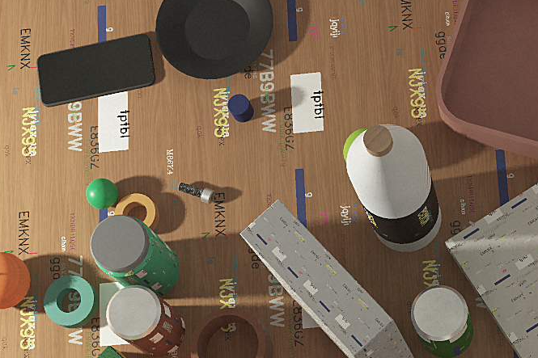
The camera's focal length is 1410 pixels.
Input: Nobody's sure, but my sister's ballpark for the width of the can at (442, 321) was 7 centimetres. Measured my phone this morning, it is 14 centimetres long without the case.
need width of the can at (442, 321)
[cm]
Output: Around 6 centimetres across.
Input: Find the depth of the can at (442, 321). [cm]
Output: 161 centimetres or so.
